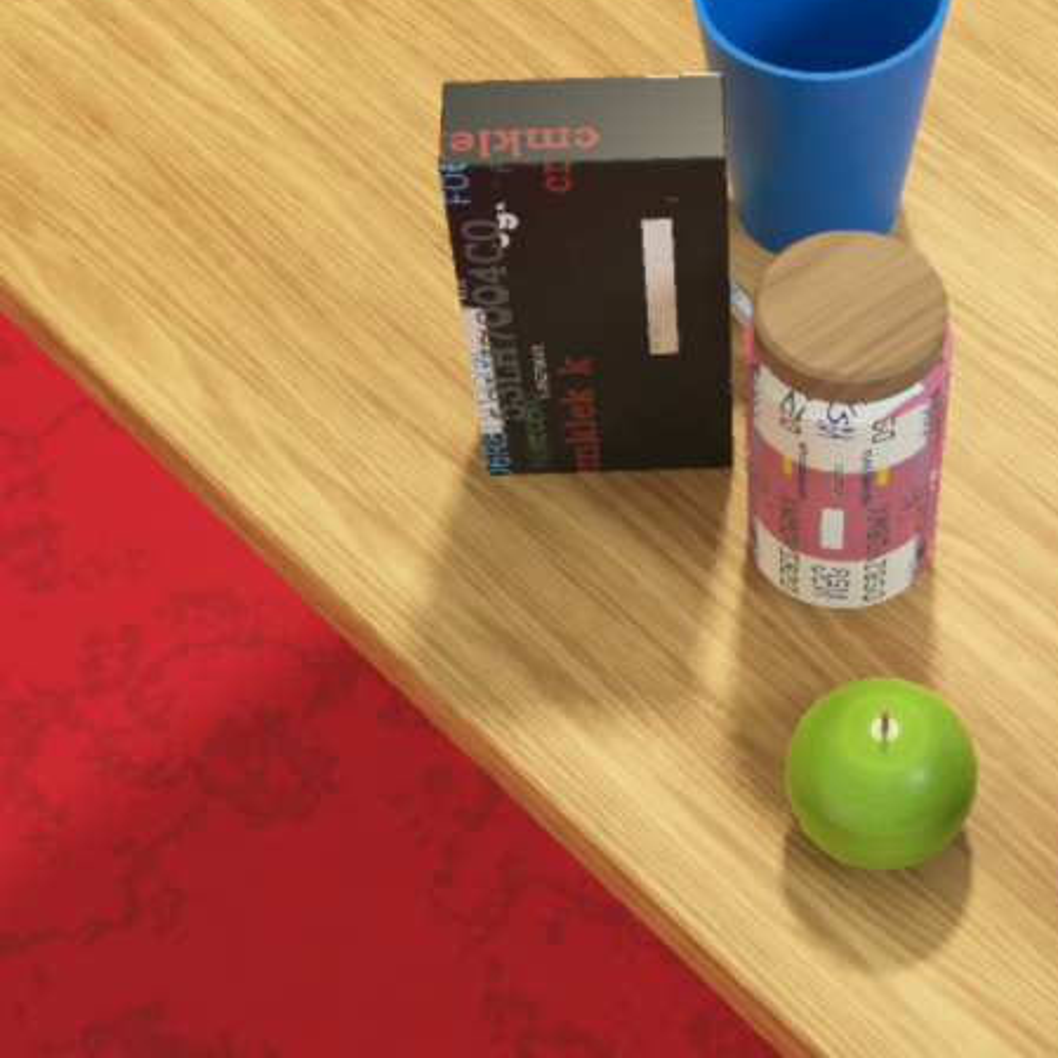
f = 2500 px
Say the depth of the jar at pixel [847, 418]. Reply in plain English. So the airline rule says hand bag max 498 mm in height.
Approximately 757 mm.

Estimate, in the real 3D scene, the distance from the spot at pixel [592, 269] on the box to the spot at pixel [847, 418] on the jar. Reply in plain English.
Roughly 99 mm in a straight line.

